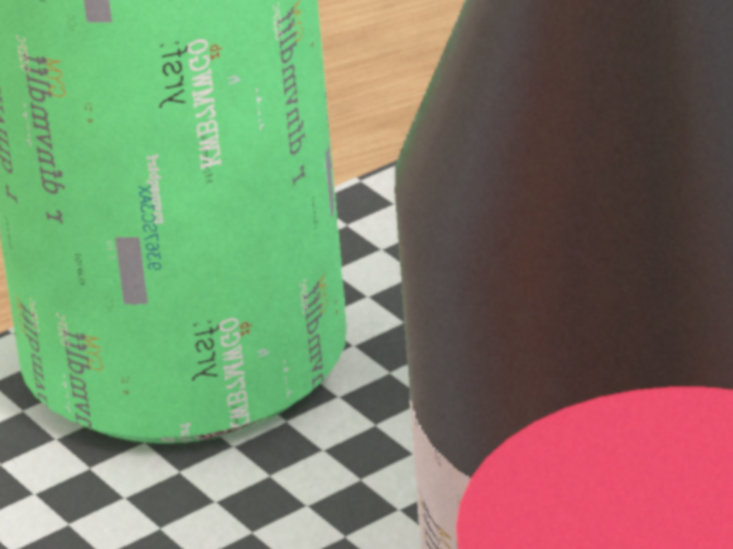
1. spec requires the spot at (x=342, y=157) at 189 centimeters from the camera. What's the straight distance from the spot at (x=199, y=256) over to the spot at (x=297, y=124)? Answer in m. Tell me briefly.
About 0.034 m.
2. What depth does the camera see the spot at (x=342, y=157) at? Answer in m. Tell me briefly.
About 2.496 m from the camera.
